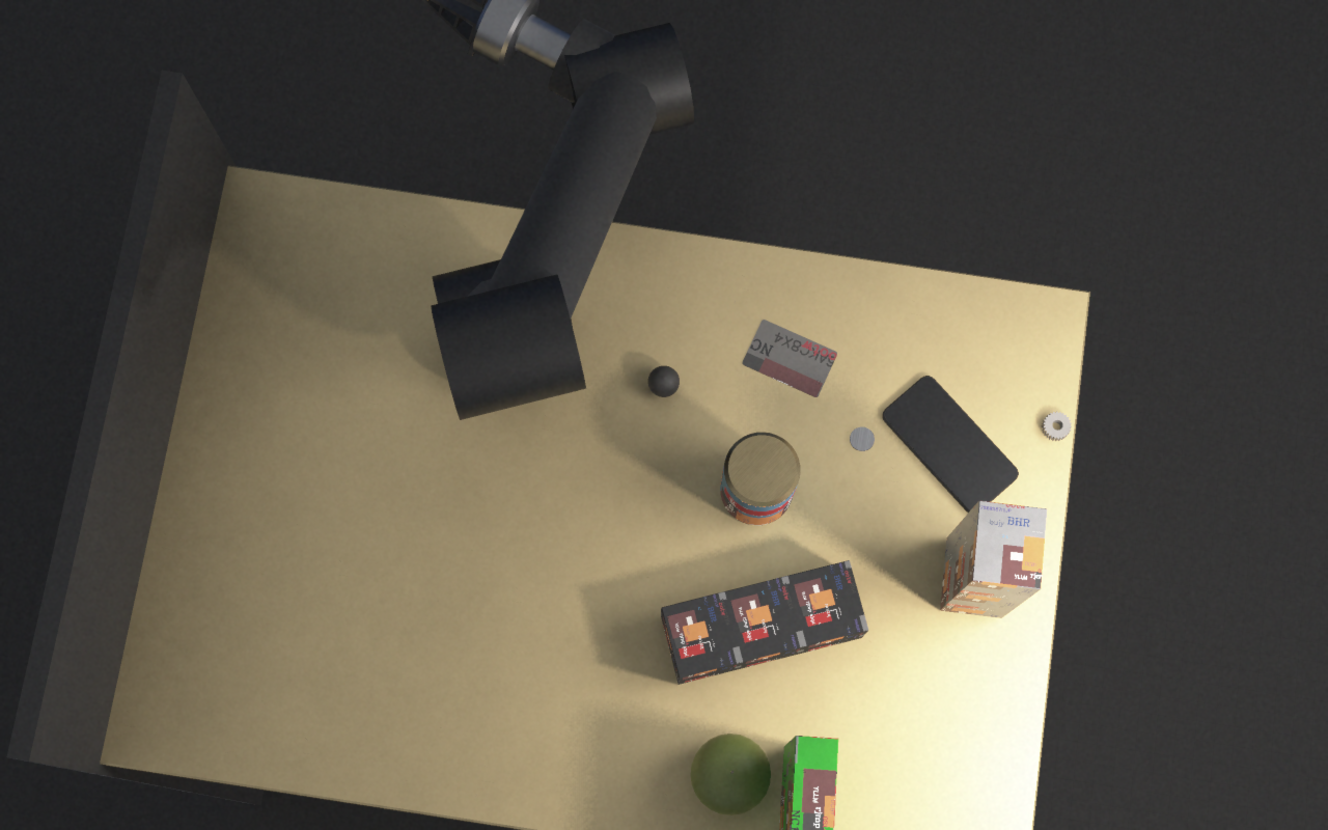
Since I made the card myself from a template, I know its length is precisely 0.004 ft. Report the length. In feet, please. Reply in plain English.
Roughly 0.3 ft. The 0.004 ft figure must have the wrong number or unit.
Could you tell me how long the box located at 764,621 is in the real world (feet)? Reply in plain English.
Maybe 0.6 ft.
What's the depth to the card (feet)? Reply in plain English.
Close to 6.7 ft.
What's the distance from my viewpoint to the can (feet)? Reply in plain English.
Roughly 6.2 ft from the viewpoint.
